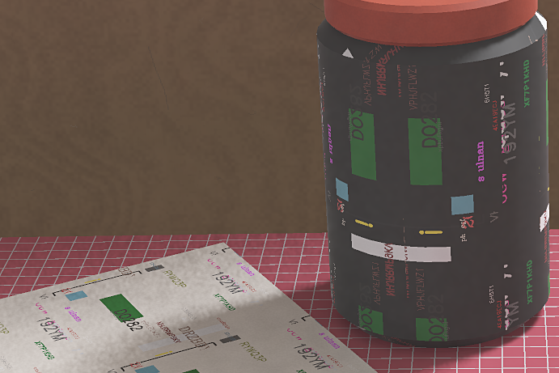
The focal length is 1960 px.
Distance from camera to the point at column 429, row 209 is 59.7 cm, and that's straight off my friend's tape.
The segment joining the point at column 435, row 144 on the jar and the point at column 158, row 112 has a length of 23.7 cm.
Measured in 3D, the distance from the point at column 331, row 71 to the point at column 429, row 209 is 5.2 cm.
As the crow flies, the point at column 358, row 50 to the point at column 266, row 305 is 10.9 cm.
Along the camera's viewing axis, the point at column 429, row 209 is 59.7 cm out.
